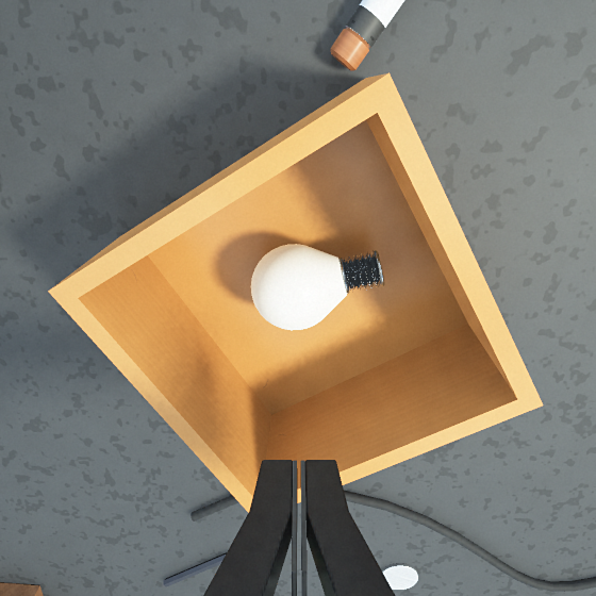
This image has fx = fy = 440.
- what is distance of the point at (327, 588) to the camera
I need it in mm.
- 100 millimetres
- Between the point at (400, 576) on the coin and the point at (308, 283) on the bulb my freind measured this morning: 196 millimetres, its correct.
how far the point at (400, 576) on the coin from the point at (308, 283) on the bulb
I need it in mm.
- 196 millimetres
